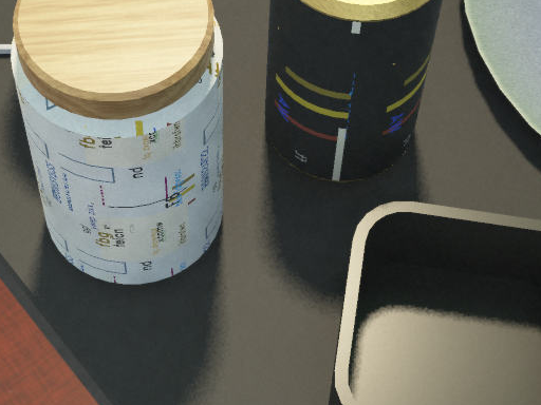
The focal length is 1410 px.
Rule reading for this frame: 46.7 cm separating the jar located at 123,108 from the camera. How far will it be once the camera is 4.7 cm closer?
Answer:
42 cm
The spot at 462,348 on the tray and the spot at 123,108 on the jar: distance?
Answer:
18.5 cm
